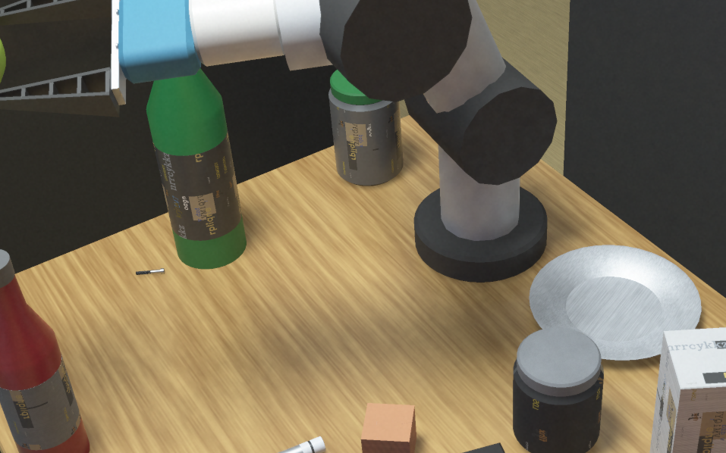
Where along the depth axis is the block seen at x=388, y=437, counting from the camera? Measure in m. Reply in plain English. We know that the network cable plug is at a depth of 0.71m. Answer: Somewhere near 1.035 m.
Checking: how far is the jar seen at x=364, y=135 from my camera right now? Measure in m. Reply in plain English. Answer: Somewhere near 1.334 m.
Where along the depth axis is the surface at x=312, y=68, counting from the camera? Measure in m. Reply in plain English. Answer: Close to 1.693 m.
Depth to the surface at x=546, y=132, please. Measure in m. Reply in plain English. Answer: Its depth is about 1.163 m.
